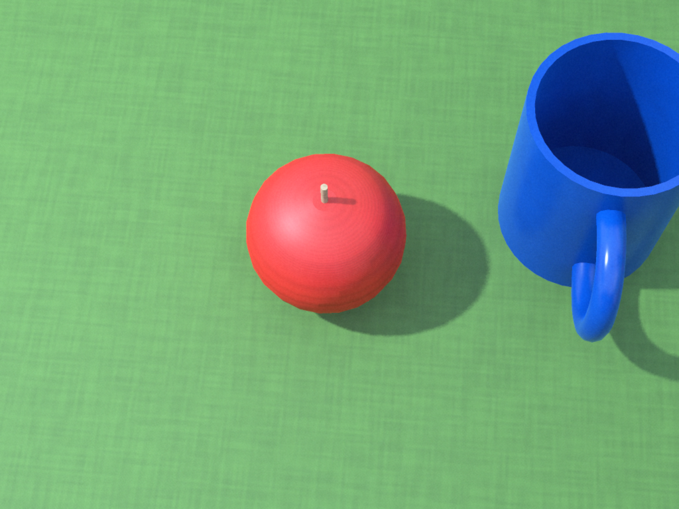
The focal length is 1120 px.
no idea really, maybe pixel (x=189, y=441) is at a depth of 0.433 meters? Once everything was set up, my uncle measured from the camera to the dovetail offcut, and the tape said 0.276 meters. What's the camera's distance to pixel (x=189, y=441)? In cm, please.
The depth is 42.1 centimeters.
